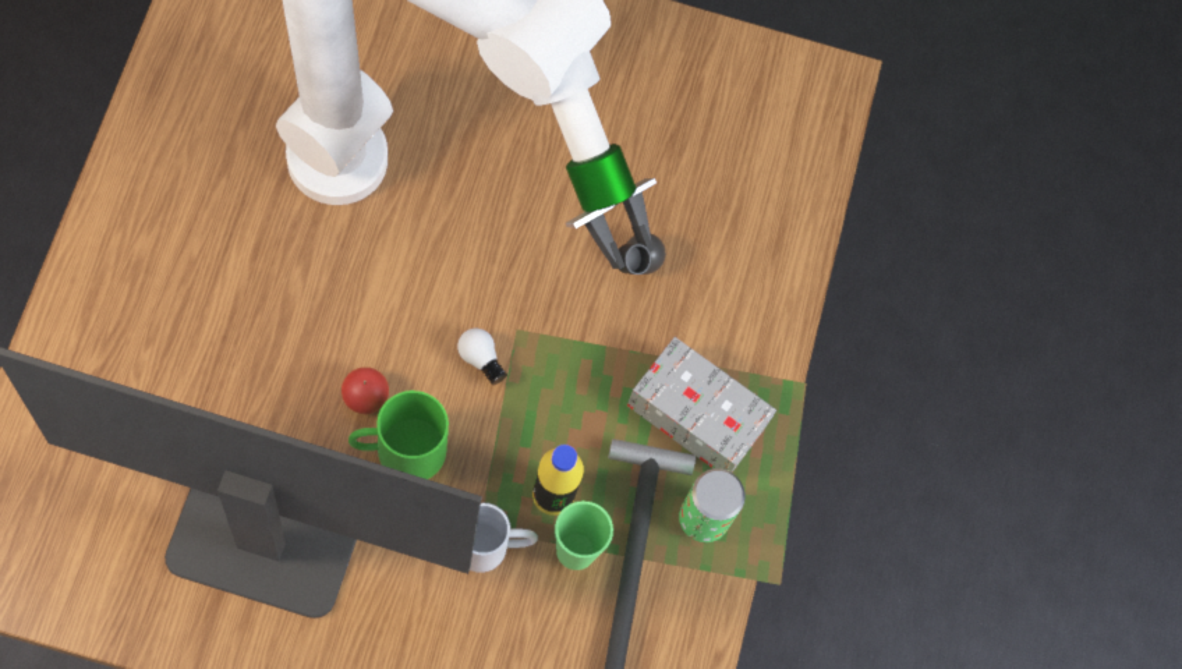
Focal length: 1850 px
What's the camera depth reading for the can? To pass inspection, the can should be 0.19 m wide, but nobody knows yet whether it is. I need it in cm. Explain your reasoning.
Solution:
Real span ~ 6.1 cm
Endpoints: (690, 491), (732, 519)
Span in pixels = sqrt((732 - 690)**2 + (519 - 491)**2) = 50 px
Depth = focal length * real span / span in pixels = 1850 * 6.1 / 50 = 225.7 cm
